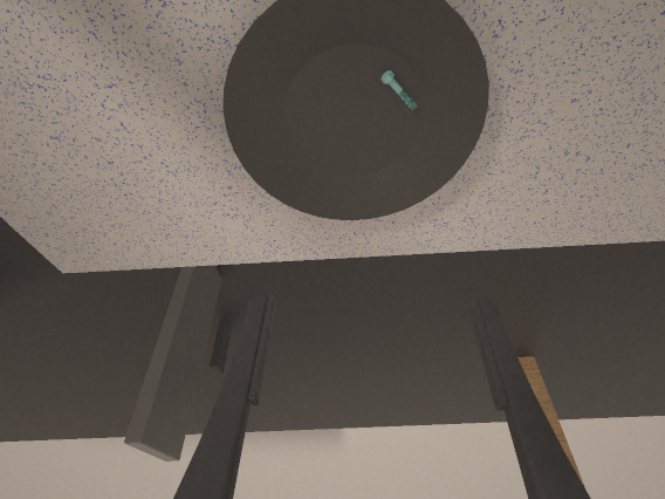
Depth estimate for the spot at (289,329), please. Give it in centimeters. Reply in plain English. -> The camera is separated from the spot at (289,329) by 233.8 cm.
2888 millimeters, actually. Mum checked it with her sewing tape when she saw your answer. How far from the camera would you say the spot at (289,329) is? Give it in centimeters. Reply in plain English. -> The spot at (289,329) sits 288.8 cm from the camera.
